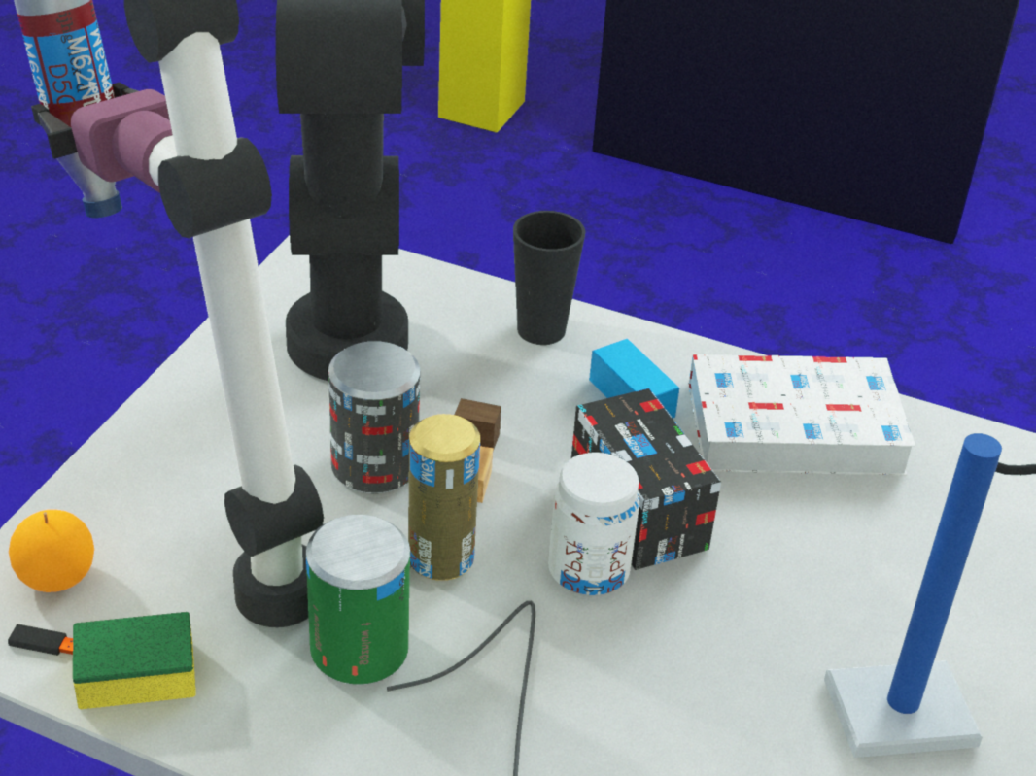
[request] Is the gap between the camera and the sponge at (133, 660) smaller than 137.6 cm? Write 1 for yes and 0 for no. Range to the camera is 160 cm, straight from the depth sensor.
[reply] 0
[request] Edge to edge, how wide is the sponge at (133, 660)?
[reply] 11.5 cm
